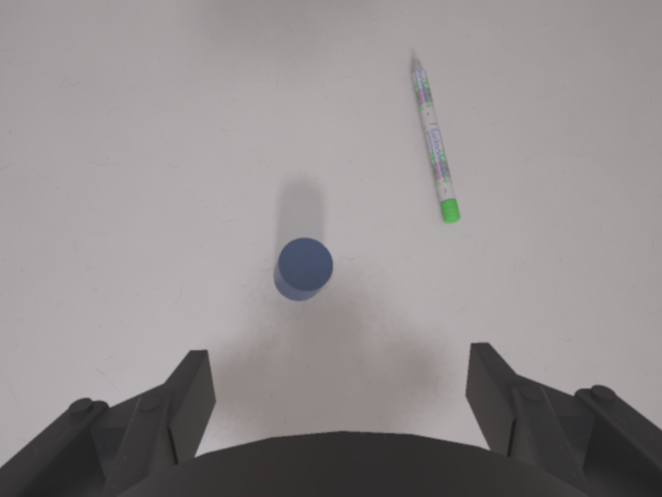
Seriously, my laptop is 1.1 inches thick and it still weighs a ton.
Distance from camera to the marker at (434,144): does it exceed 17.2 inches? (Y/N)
N
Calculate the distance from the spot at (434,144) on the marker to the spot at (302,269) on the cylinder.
Somewhere around 5.8 inches.
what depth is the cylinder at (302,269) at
Maybe 8.9 inches.
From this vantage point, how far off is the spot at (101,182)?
9.5 inches or so.
